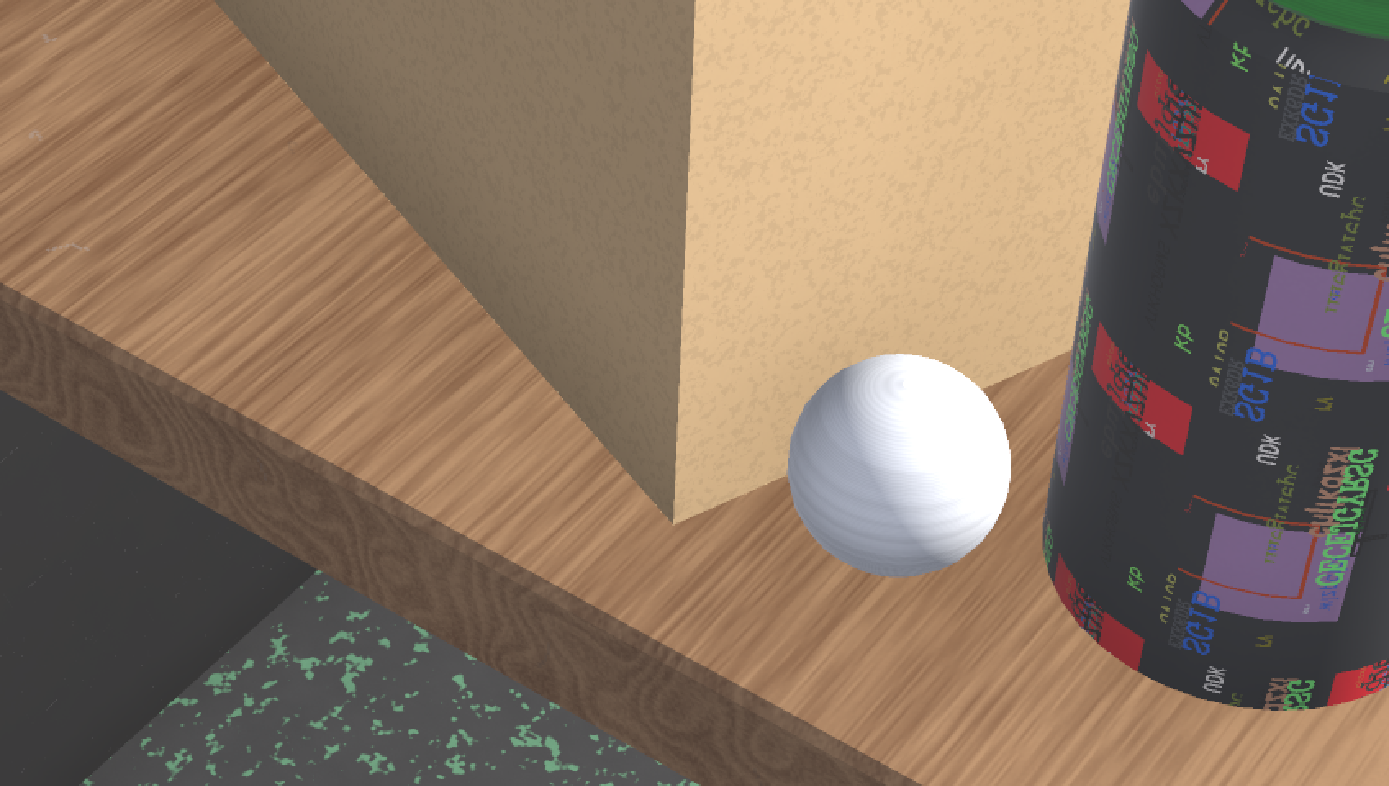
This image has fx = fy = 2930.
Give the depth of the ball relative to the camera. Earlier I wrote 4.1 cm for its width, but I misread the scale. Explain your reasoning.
True size ≈ 3.7 cm
Edge pixels: (788, 465), (1009, 465)
Apparent size = 1009 - 788 = 221 px
Depth = focal length · true size / apparent size = 2930 · 3.7 / 221 = 49.1 cm
